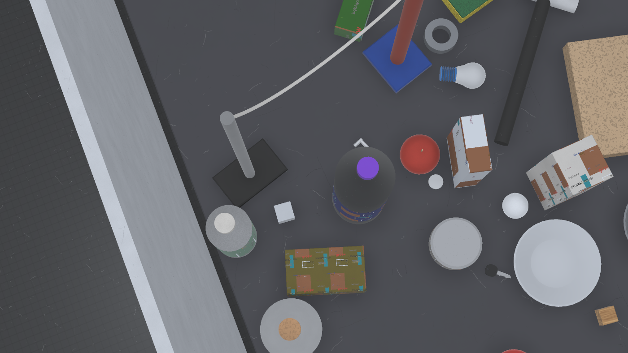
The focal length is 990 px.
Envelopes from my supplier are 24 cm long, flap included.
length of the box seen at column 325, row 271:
13 cm.
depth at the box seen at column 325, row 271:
156 cm.
